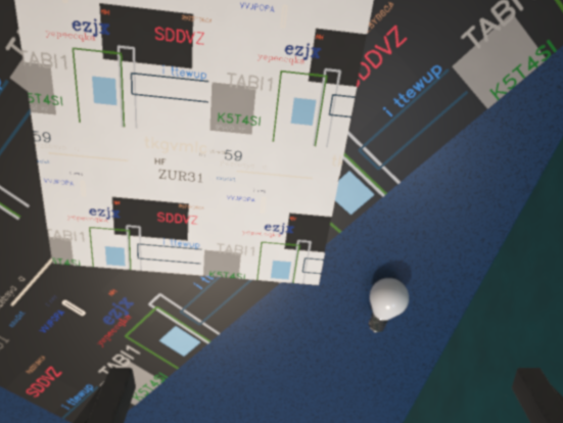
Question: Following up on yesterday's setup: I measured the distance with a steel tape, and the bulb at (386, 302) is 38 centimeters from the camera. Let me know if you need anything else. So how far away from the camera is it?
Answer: 38 centimeters

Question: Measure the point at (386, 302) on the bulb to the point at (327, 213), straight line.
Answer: about 8.4 centimeters

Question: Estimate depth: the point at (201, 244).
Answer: about 38.2 centimeters

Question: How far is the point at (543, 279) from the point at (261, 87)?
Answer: about 59 centimeters

